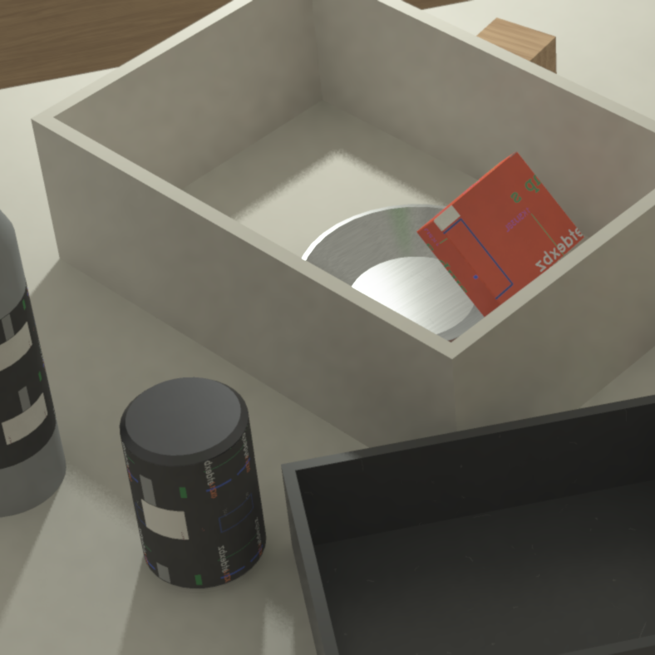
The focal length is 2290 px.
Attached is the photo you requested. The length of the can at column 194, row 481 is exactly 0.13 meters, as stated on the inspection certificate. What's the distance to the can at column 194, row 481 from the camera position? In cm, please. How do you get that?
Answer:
Actual size = 13.0 cm (given)
Endpoints: (177, 378), (208, 587)
Size in the image = sqrt((208 - 177)^2 + (587 - 378)^2) = 211 px
Depth = focal length * actual size / size in the image = 2290 * 13.0 / 211 = 141.1 cm
